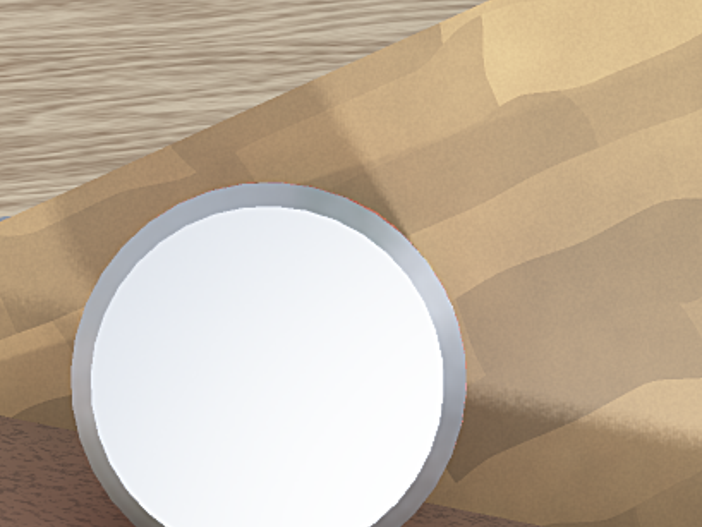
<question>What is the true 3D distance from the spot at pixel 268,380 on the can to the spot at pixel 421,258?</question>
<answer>0.032 metres</answer>
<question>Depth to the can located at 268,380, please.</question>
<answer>The camera is 0.273 metres from the can located at 268,380.</answer>
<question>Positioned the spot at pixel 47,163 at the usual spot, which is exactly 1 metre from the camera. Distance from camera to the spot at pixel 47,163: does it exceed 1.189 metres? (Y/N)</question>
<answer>N.</answer>
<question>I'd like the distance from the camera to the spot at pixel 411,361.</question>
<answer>0.254 metres.</answer>
